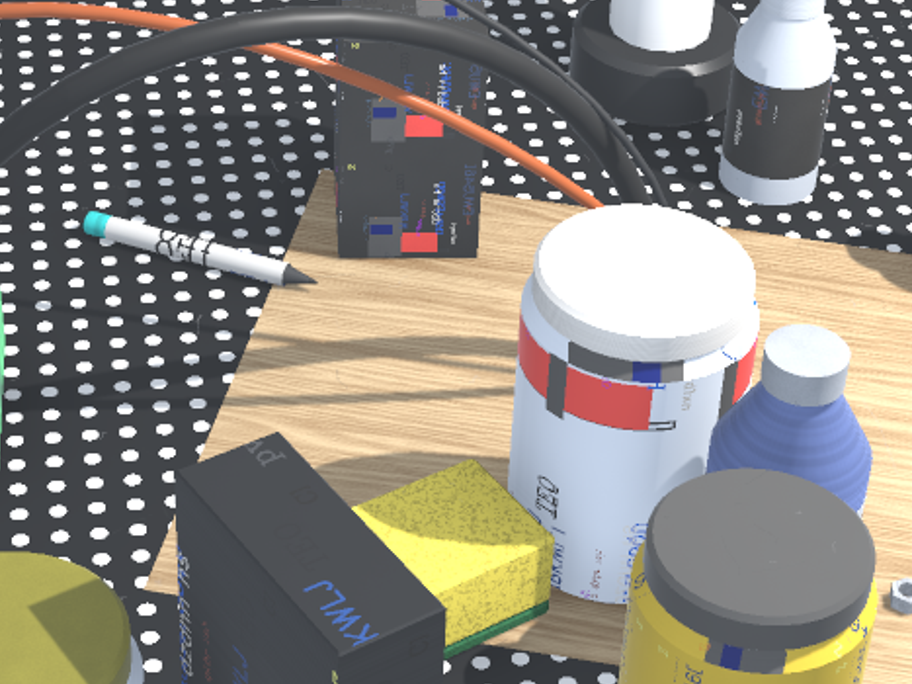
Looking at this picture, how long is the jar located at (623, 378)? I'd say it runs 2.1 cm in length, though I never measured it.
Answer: 15.3 cm
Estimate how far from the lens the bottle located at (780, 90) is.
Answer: 114.7 cm
